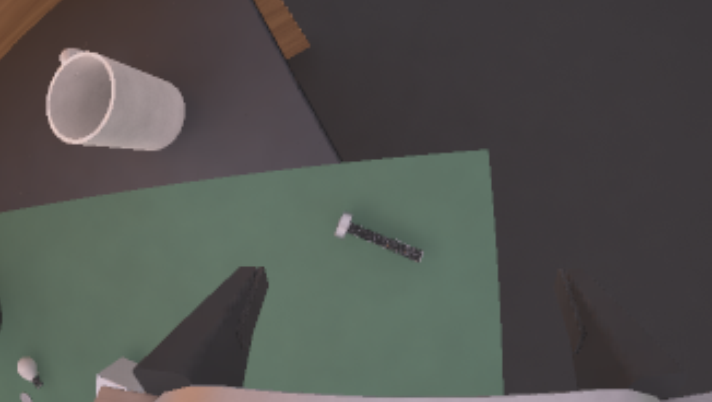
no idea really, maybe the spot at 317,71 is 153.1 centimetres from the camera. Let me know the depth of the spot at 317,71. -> 125 centimetres
